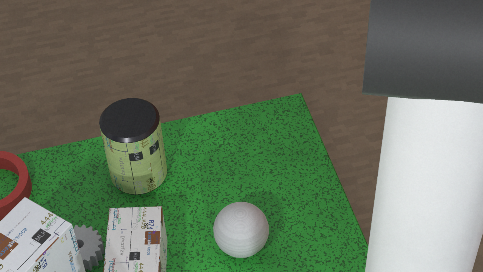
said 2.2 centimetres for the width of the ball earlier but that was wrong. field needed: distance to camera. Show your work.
Real size ≈ 6.5 cm
Endpoints: (221, 249), (260, 210)
Size in the image = √((260 − 221)² + (249 − 210)²) = 55 px
Focal length ≈ 910 px
Depth = focal length × real size ÷ size in the image = 910 × 6.5 ÷ 55 = 107.5 cm
